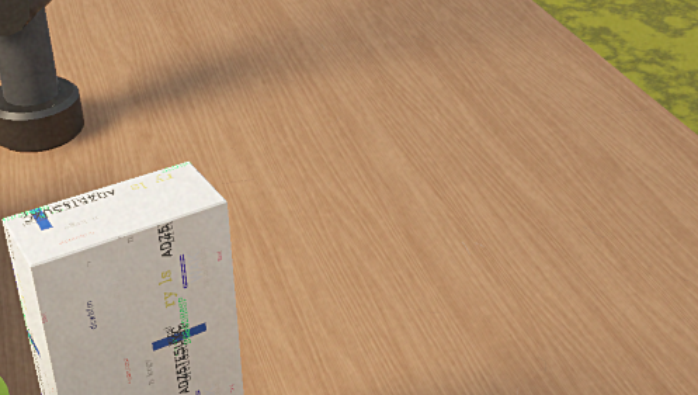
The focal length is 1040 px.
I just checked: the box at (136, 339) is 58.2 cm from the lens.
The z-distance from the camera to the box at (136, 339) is 58.2 cm.
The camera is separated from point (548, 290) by 85.3 cm.
